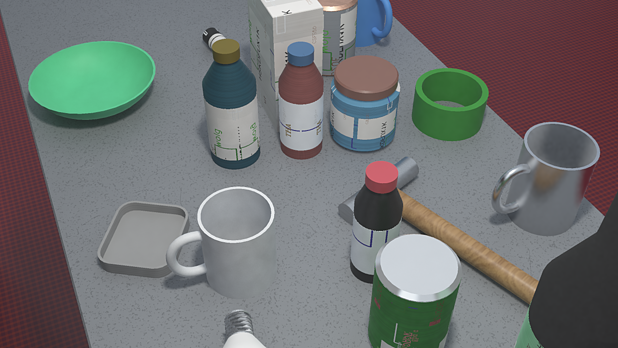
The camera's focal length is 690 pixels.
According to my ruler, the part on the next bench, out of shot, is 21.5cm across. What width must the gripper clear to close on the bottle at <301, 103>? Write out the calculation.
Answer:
Distance: about 79.6 cm
Endpoints: (278, 100), (323, 100)
Size in pixels = 323 - 278 = 45 px
Actual size = distance * size in pixels / focal length = 79.6 * 45 / 690 = 5.2 cm
